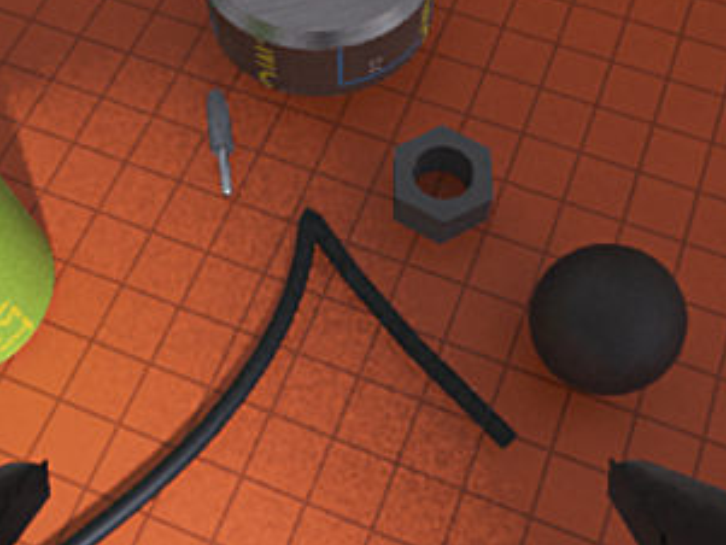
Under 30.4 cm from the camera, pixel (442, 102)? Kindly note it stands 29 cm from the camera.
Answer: yes
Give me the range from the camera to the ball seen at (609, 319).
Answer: 21.6 cm
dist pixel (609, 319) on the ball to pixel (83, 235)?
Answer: 16.1 cm
